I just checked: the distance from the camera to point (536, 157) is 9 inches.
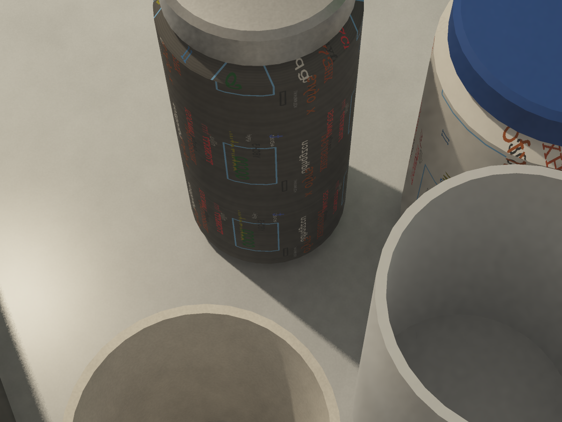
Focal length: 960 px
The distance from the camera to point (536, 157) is 9 inches.
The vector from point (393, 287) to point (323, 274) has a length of 2.6 inches.
